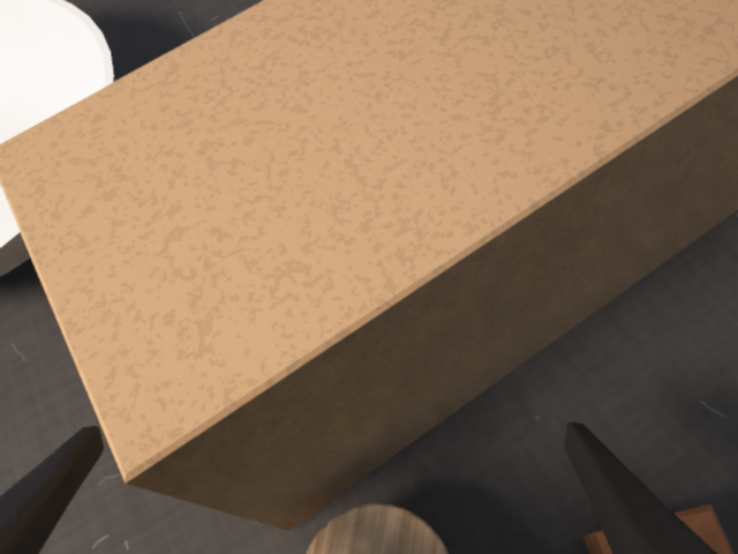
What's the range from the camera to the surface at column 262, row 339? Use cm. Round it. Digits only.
9

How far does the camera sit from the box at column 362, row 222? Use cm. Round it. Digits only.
10

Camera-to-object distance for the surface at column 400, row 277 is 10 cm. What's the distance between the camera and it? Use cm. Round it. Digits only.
10

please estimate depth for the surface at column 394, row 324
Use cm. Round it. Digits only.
11

